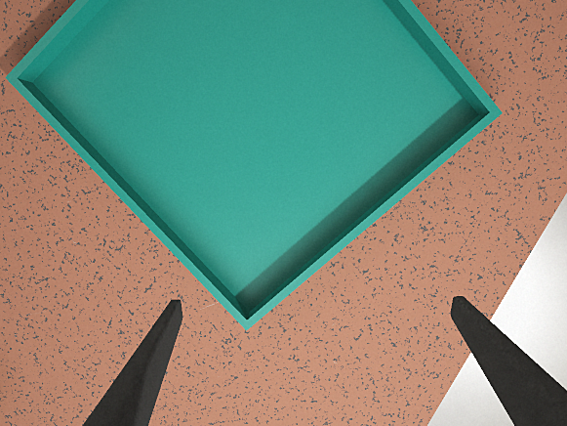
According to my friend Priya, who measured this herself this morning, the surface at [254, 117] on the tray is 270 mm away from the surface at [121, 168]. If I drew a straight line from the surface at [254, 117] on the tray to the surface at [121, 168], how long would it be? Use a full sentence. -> A straight line from the surface at [254, 117] on the tray to the surface at [121, 168] would be 270 mm long.
